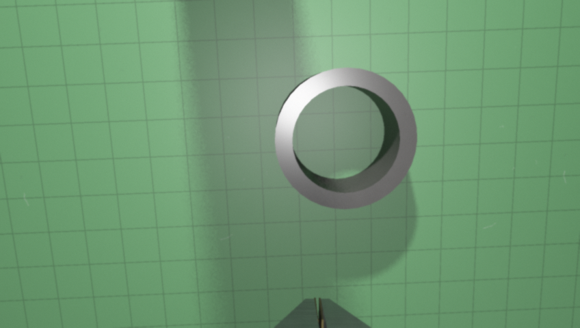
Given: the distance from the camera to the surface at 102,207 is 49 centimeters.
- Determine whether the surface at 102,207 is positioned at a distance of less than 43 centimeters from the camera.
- No
